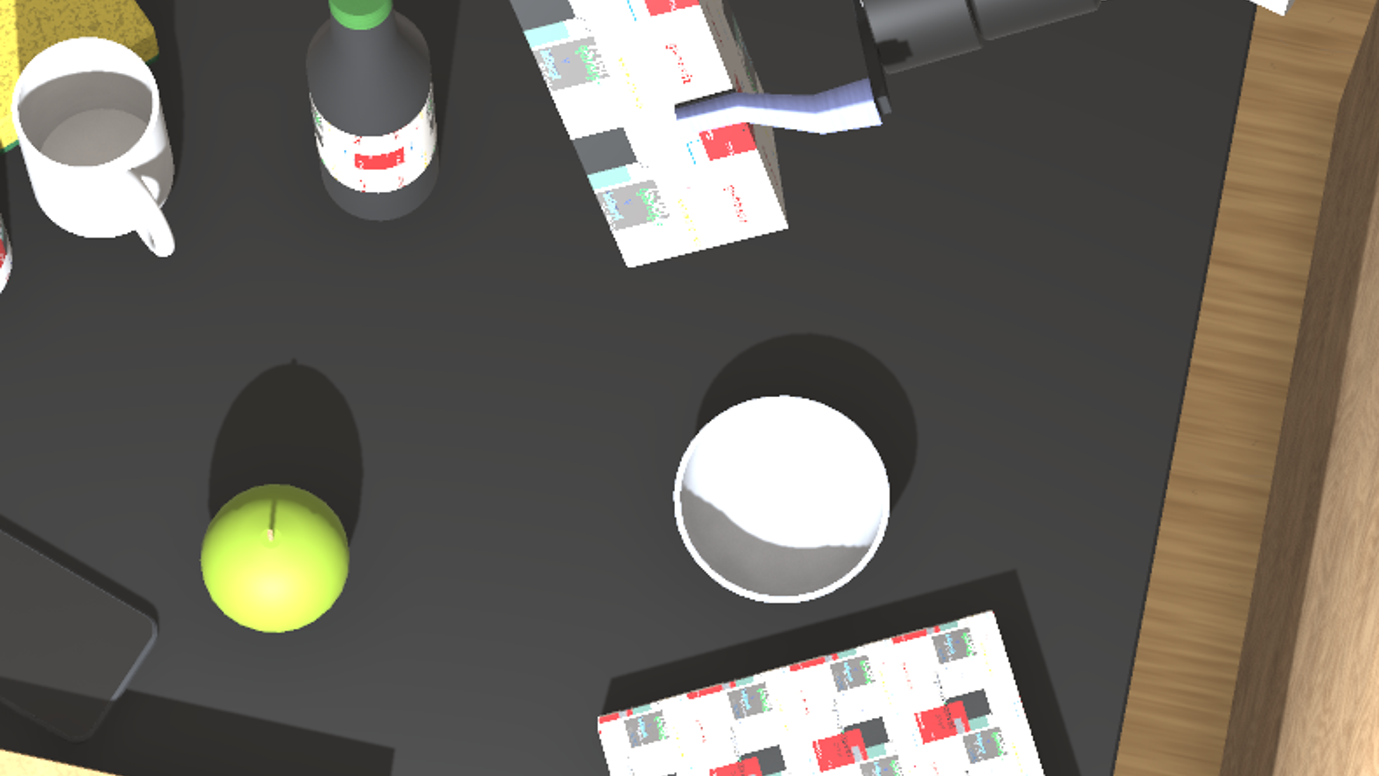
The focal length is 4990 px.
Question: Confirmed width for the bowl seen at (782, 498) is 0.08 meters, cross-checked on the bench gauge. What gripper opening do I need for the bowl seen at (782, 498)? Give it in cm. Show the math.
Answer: Actual size = 8.0 cm (your figure)
There's nothing to calculate: the width is 8.0 cm.
